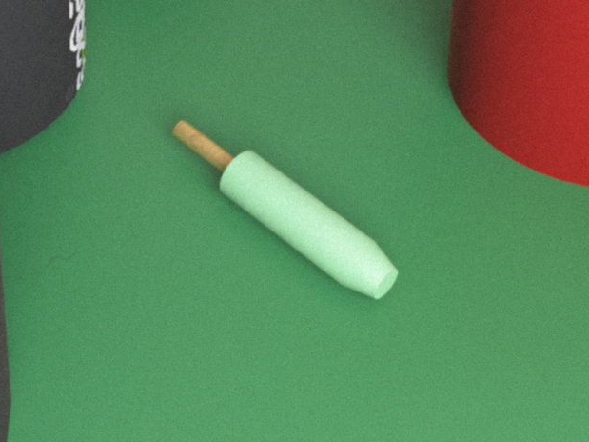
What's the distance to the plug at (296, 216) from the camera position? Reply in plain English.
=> The distance from the camera to the plug at (296, 216) is 242 millimetres.
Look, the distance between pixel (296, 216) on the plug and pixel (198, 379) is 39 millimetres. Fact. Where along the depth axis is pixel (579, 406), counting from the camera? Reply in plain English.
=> The camera is separated from pixel (579, 406) by 233 millimetres.
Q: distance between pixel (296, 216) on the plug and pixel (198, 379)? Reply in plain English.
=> The vector from pixel (296, 216) on the plug to pixel (198, 379) has a length of 39 millimetres.
